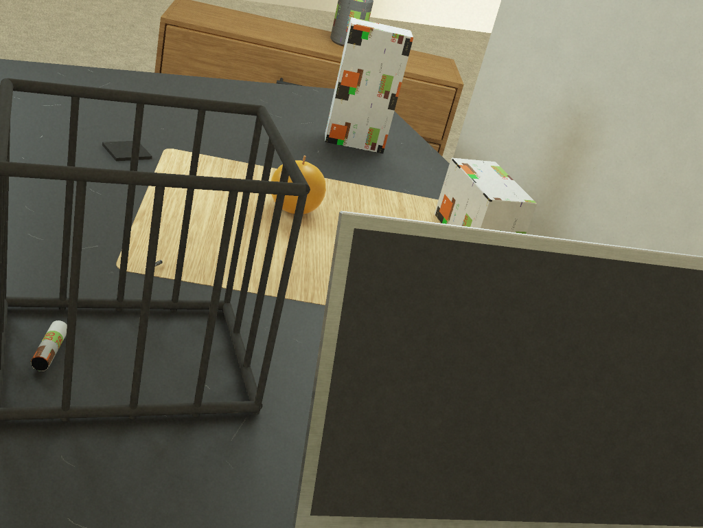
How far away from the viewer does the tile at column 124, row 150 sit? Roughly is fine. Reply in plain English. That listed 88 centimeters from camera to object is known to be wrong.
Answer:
100 centimeters.
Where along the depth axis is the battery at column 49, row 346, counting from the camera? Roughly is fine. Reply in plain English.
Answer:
64 centimeters.
